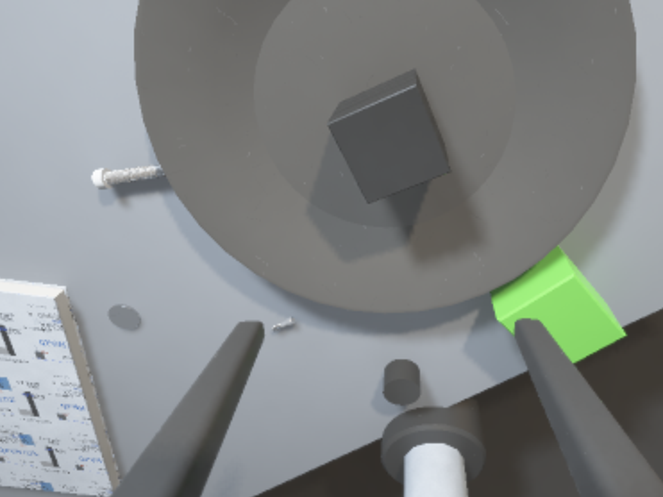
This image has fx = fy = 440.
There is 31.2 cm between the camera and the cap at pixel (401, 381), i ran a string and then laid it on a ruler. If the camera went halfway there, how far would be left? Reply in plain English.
That would be 15.6 cm.
